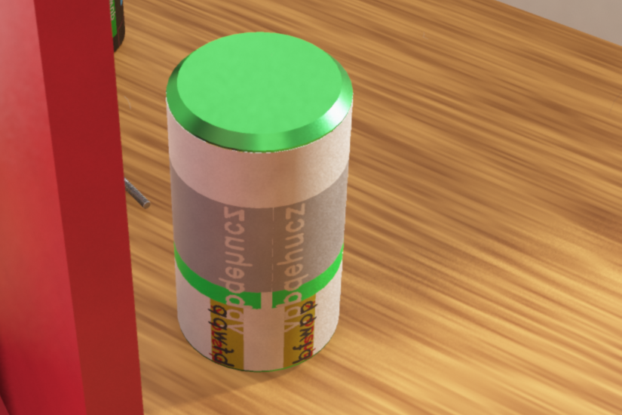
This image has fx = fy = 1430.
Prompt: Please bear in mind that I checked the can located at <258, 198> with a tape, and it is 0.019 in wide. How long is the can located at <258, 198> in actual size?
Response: Approx. 5.2 in

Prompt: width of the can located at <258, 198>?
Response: That 0.019 in doesn't fit this picture. I'd estimate 2.5 in.

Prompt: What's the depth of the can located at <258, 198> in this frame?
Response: Approx. 19.5 in

